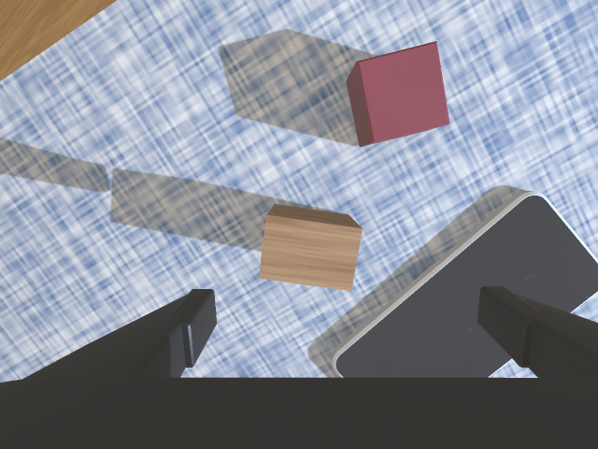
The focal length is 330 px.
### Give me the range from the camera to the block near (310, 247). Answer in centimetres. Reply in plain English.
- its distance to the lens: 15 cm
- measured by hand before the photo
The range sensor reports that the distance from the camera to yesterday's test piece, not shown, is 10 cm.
It's 15 cm, as stated.

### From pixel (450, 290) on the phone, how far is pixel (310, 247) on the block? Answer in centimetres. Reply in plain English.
I get 10 cm.

